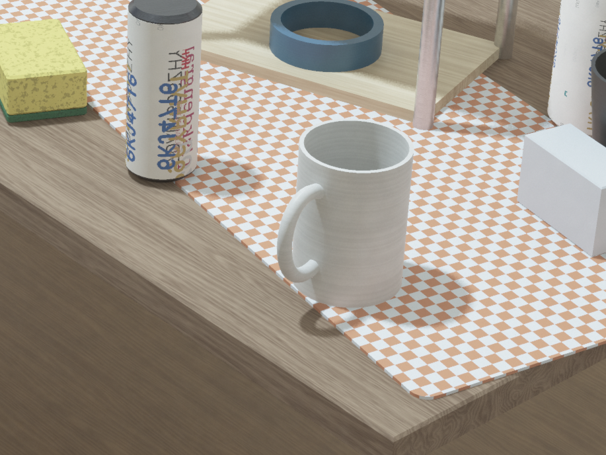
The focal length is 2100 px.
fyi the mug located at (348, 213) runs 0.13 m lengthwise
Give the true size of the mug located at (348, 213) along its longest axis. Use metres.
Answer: 0.13 m
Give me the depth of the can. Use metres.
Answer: roughly 1.54 m
